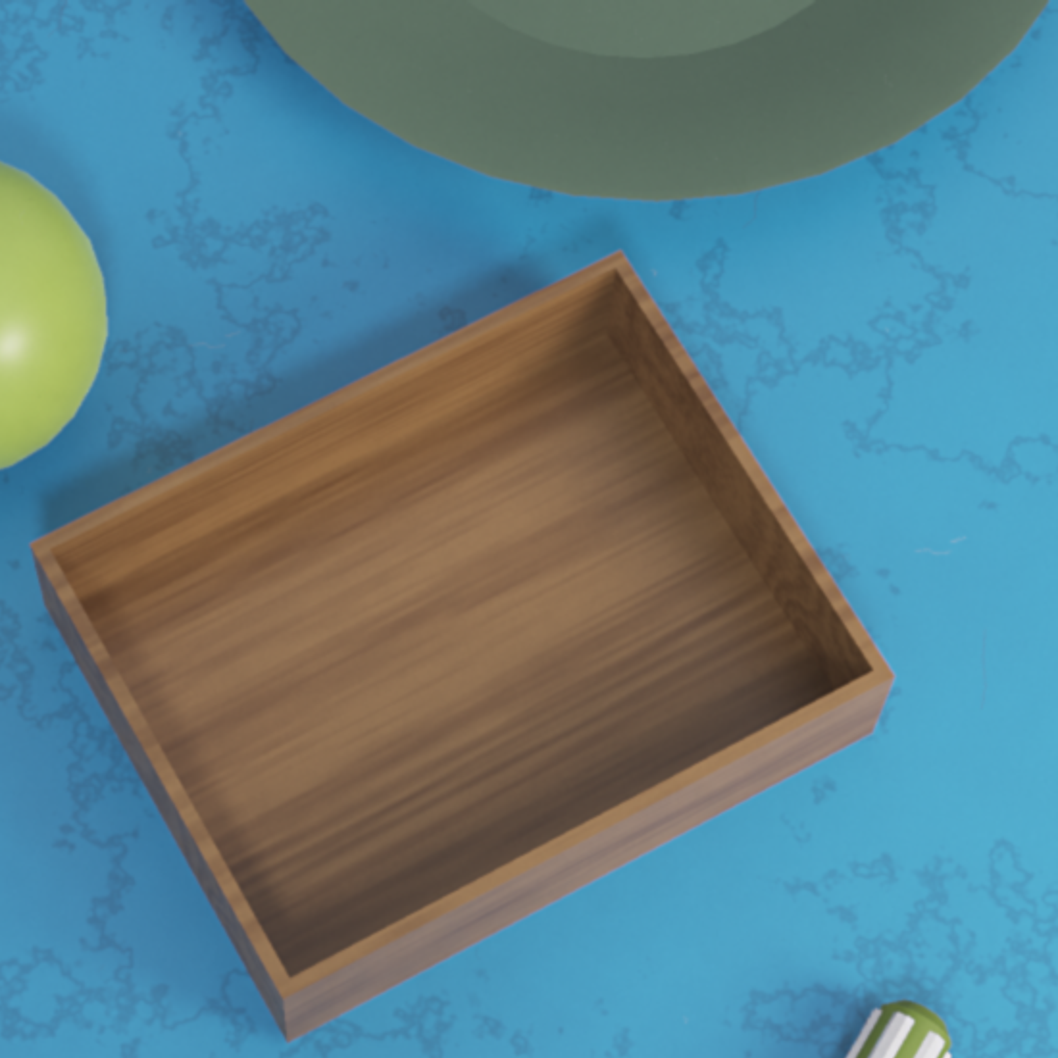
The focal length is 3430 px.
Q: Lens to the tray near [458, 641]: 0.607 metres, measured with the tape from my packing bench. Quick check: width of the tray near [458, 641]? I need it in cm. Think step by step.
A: Depth = 60.7 cm (from the question)
Endpoints: (151, 797), (762, 472)
Apparent span = √((762 - 151)² + (797 - 472)²) = 692 px
True span = depth × apparent span / focal length = 60.7 × 692 / 3430 = 12.2 cm
